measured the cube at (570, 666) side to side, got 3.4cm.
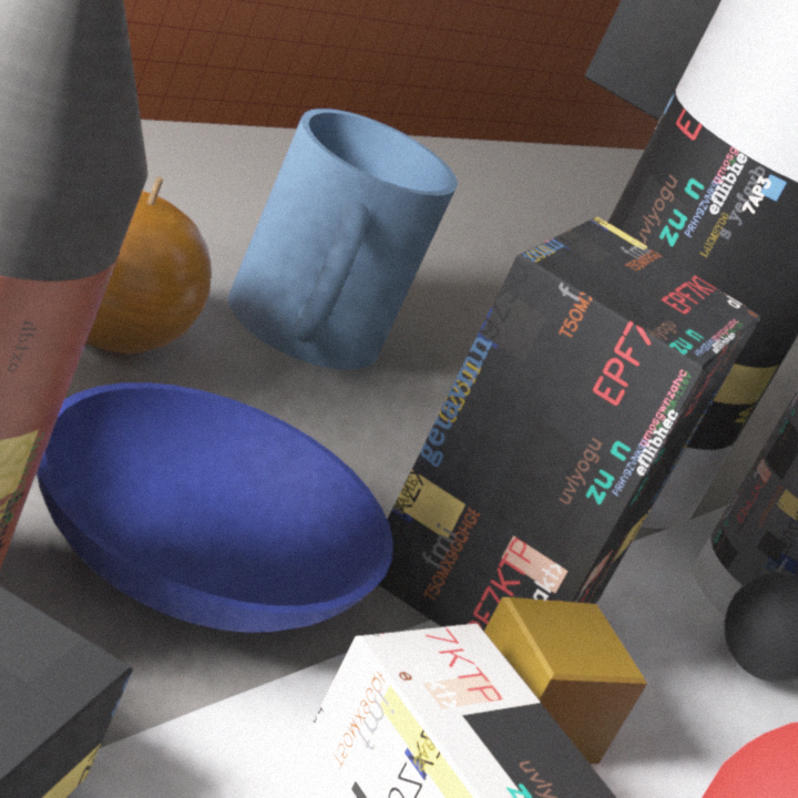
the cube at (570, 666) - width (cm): 3.4
